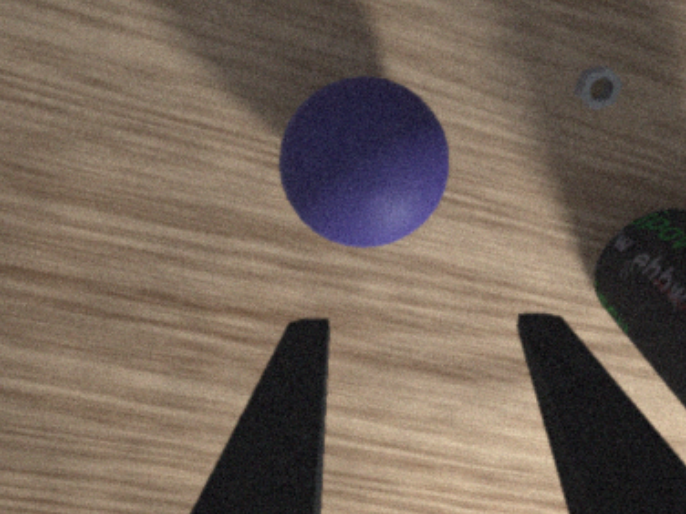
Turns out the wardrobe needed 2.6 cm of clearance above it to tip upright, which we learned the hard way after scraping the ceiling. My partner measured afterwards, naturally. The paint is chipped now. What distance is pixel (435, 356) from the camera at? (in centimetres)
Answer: 31.7
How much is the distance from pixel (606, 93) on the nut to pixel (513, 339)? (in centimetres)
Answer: 13.5
